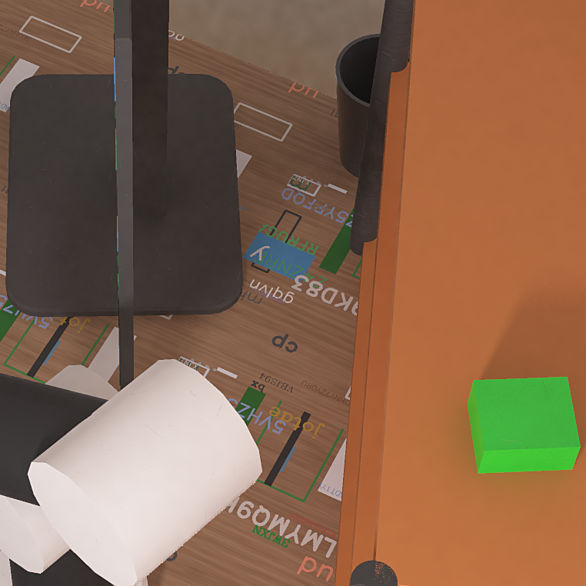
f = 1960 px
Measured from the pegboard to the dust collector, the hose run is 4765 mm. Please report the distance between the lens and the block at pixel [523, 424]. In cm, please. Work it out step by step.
Actual size ~ 4.7 cm
Edges: (471, 427), (575, 422)
Size in the image = sqrt((575 - 471)**2 + (427 - 422)**2) = 104 px
Distance = focal length * actual size / size in the image = 1960 * 4.7 / 104 = 88.6 cm
